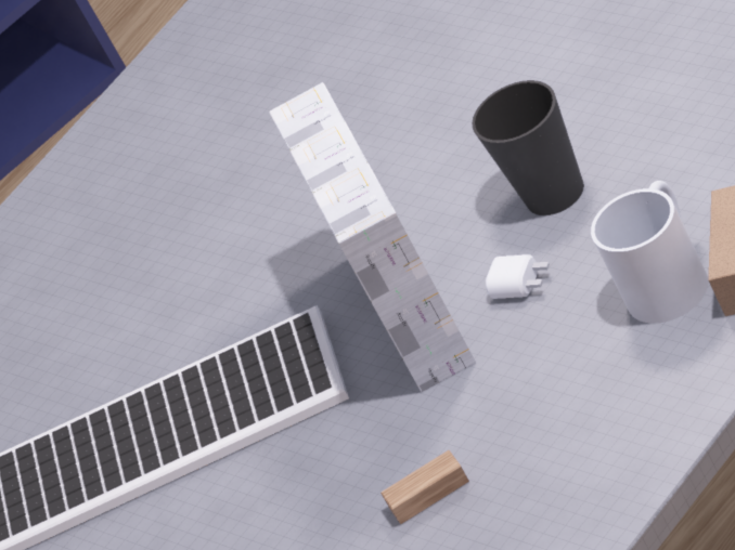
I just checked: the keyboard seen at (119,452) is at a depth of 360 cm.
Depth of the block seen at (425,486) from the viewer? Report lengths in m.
The depth is 3.4 m.
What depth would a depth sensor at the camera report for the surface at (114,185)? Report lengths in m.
It's 3.93 m away.
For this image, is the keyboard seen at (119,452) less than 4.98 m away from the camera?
yep
